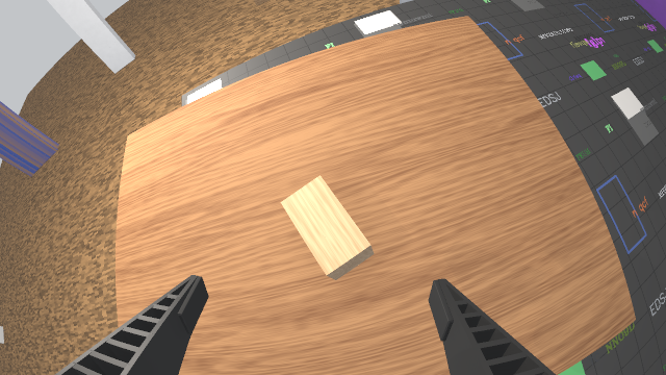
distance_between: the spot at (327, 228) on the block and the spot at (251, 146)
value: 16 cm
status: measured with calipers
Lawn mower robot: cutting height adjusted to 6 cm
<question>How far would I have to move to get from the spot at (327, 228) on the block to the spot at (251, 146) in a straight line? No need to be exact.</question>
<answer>16 cm</answer>
